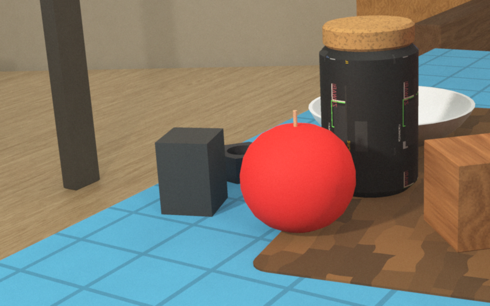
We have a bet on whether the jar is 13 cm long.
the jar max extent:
12.9 cm
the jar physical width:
6.7 cm
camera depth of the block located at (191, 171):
58.5 cm
